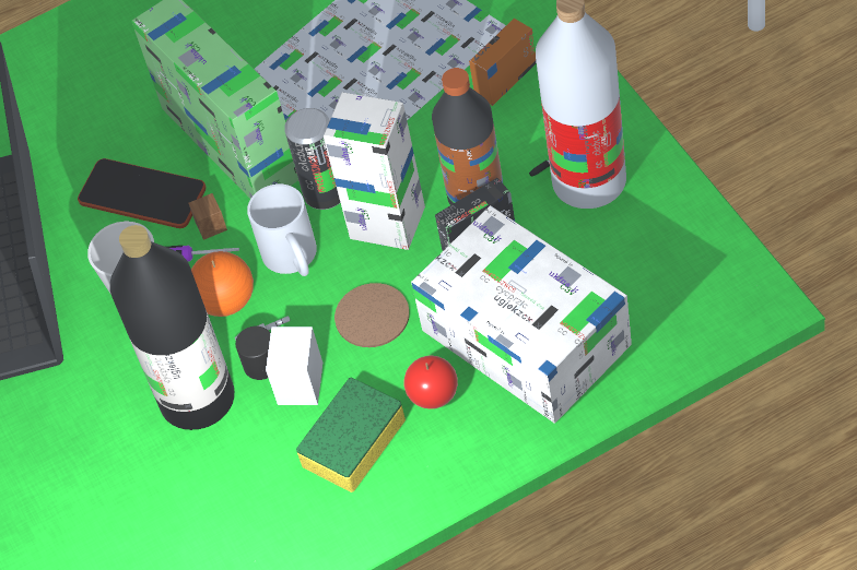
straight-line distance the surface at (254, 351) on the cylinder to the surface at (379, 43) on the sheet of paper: 50 cm
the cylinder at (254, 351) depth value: 254 cm
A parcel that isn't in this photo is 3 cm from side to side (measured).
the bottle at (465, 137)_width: 7 cm
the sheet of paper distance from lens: 284 cm
